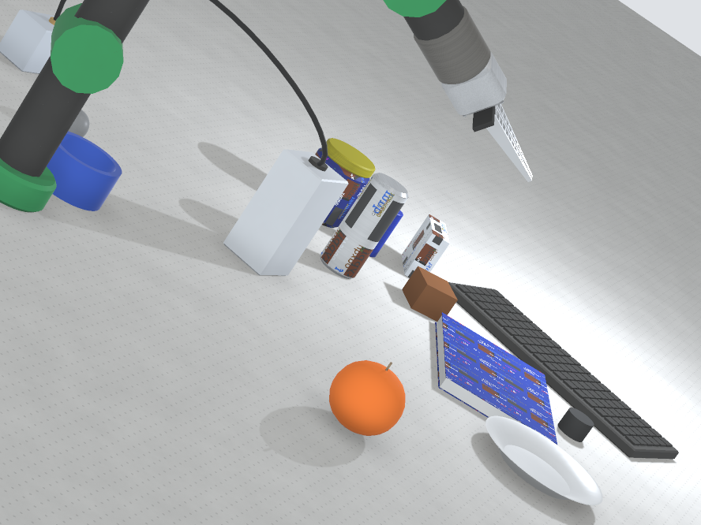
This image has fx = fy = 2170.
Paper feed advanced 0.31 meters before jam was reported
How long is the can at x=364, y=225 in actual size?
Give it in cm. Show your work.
Distance ≈ 273.3 cm
Opposite edges: (333, 272), (395, 179)
Apparent span = √((395 − 333)² + (272 − 179)²) = 112 px
Real span = distance × apparent span / focal length = 273.3 × 112 / 2170 = 14.1 cm
